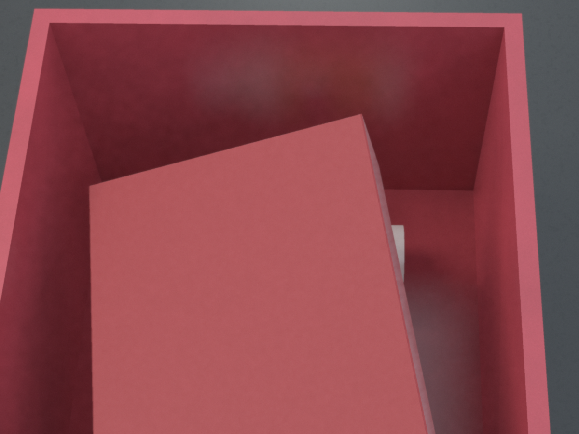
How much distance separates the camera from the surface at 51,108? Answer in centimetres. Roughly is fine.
65 centimeters
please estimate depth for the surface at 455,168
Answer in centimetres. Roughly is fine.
75 centimeters
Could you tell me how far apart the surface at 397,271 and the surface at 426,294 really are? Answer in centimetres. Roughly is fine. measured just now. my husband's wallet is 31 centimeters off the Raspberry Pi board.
17 centimeters
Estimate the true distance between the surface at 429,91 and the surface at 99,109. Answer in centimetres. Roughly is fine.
19 centimeters
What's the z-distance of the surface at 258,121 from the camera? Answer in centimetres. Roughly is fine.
72 centimeters
